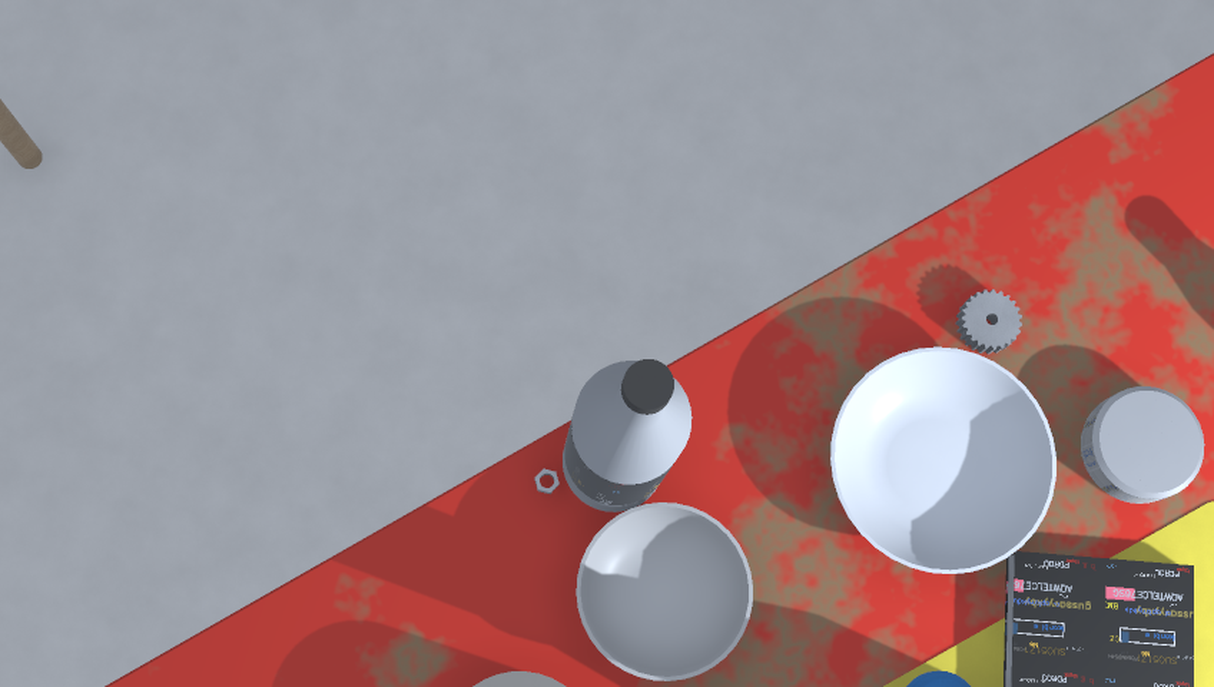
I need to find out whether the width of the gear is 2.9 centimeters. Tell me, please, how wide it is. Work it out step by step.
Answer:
Distance from the camera ≈ 134.7 cm
Edge pixels: (965, 339), (1014, 302)
Span in the image = √((1014 − 965)² + (339 − 302)²) = 61 px
Focal length ≈ 1780 px
Real span = distance from the camera × span in the image ÷ focal length = 134.7 × 61 ÷ 1780 = 4.6 cm
